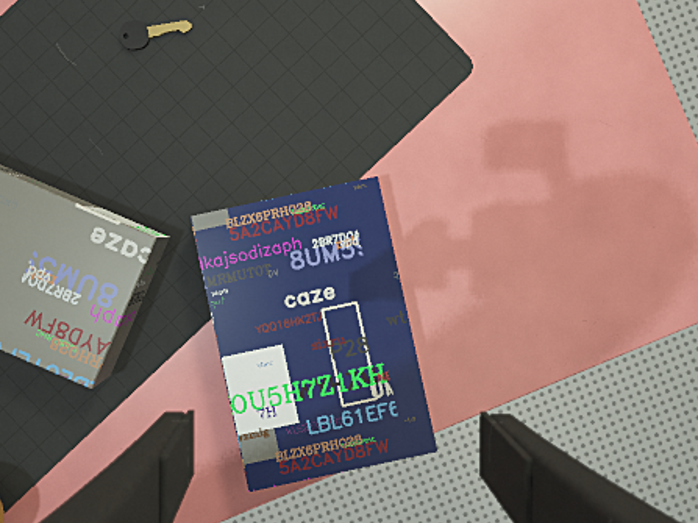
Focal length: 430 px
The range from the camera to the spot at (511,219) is 31.4 cm.
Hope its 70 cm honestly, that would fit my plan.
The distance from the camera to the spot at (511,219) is 31.4 cm.
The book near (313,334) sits 27.4 cm from the camera.
